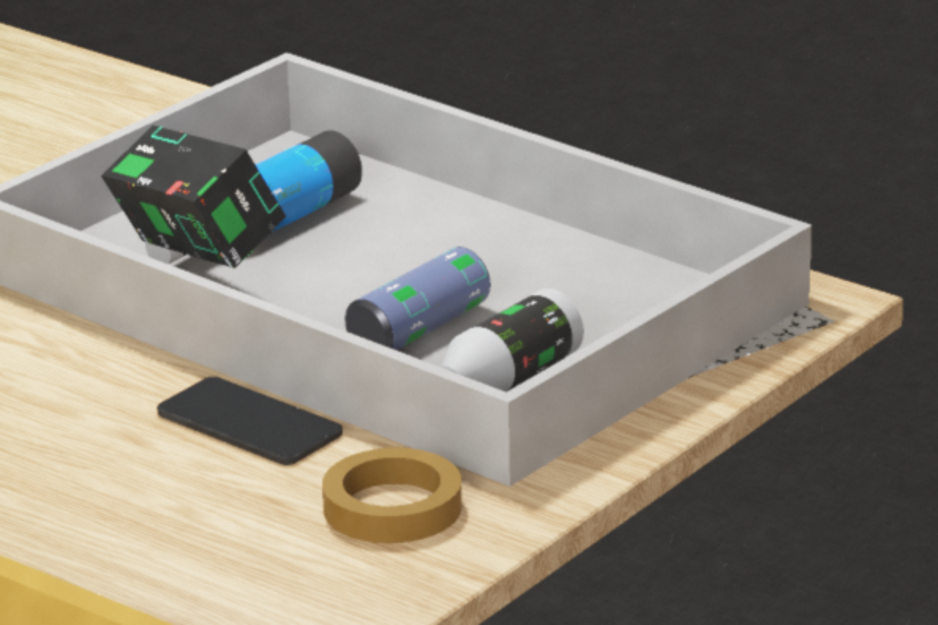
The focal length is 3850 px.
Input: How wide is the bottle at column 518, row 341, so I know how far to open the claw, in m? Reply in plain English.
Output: The span of the bottle at column 518, row 341 from edge to edge is 0.06m.
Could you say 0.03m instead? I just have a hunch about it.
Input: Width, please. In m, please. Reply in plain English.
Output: The physical width of the bottle at column 518, row 341 comes out to 0.06m.
